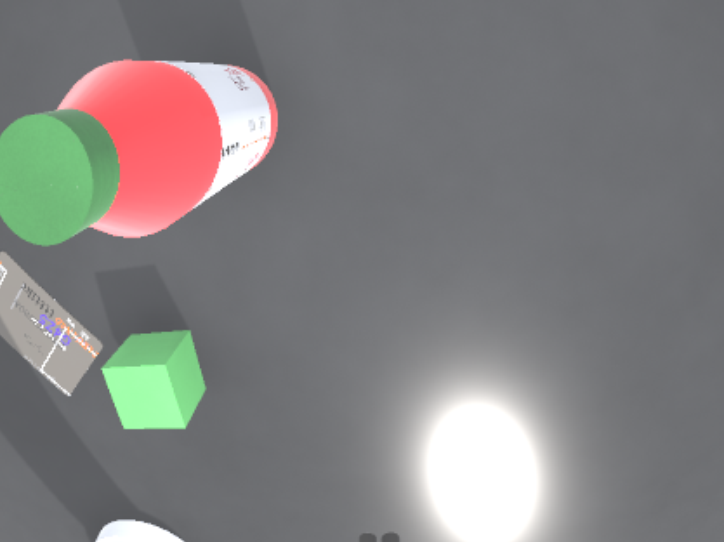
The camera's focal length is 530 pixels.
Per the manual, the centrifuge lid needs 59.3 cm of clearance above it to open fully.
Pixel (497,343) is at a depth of 27.1 cm.
